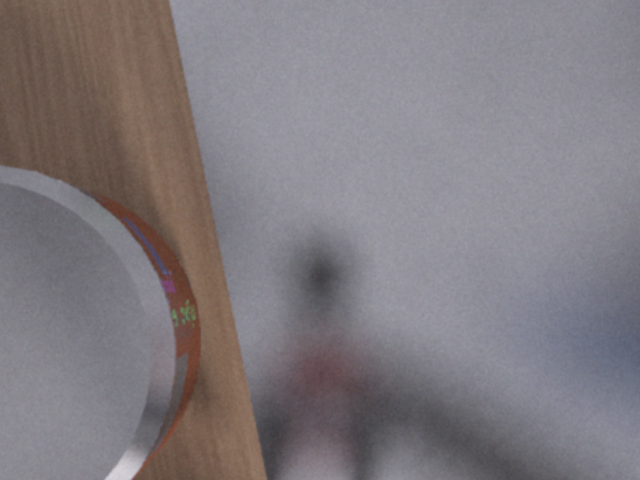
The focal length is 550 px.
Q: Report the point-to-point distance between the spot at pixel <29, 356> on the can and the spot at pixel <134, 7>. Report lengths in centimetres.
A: 9.9 cm
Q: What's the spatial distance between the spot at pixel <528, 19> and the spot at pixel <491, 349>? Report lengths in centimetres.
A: 9.4 cm
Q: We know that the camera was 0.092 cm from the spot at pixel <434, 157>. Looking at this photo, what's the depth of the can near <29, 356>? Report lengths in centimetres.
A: 11.8 cm
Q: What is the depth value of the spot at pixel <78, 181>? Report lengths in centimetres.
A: 15.6 cm
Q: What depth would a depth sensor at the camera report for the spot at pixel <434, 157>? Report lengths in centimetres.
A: That 0.092 cm doesn't fit this picture. I'd estimate 15.6 cm.
